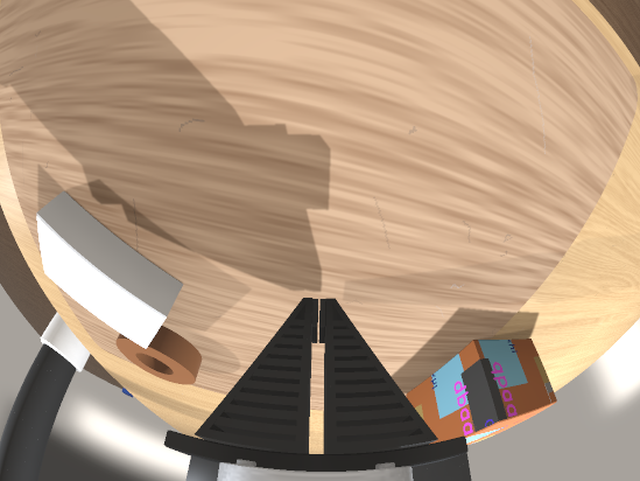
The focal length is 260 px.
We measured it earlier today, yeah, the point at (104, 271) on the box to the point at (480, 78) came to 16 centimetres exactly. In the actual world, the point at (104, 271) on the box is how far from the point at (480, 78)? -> 16 centimetres.
